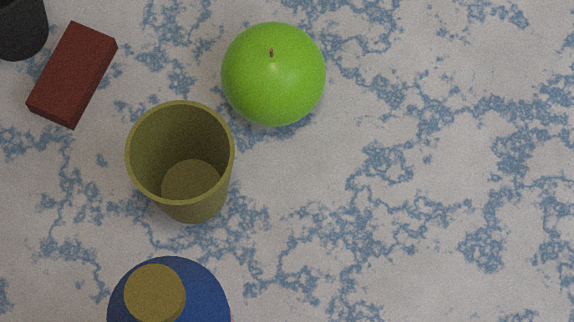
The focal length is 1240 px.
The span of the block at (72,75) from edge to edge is 3.8 cm.
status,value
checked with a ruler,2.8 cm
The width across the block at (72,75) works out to 2.8 cm.
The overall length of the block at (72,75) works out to 5.2 cm.
